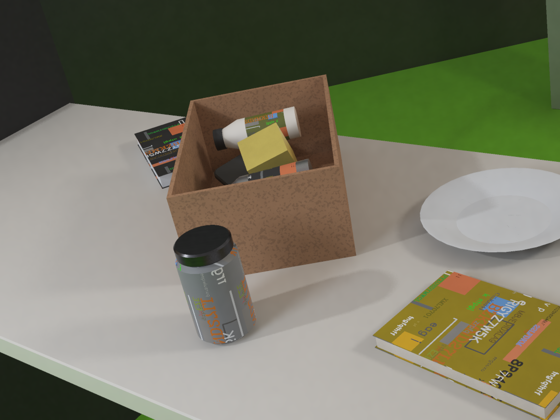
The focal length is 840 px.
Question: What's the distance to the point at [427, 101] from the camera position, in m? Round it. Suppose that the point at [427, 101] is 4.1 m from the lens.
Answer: 4.1

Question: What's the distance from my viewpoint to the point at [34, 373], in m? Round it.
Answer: 2.18

